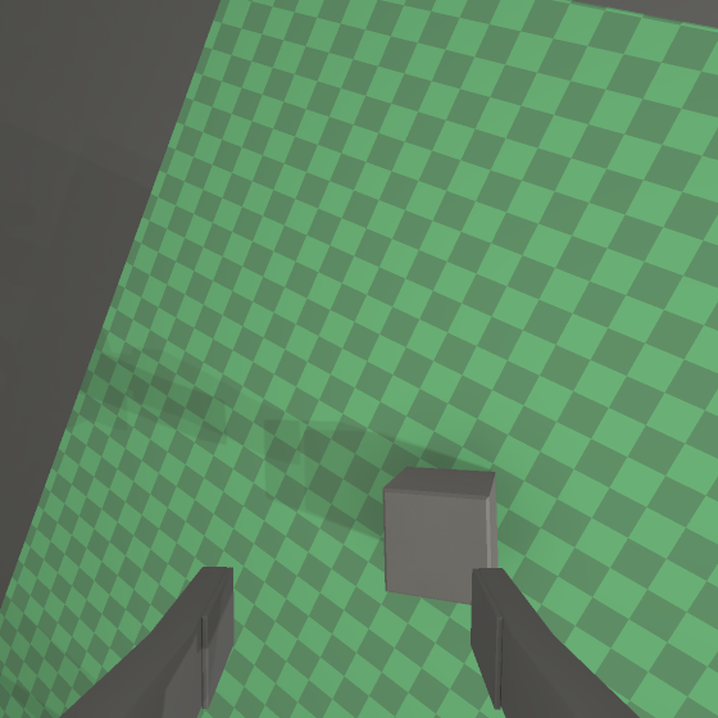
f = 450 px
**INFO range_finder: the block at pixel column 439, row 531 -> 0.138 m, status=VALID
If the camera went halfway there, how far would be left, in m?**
0.069 m

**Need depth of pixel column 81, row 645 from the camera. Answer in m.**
0.236 m

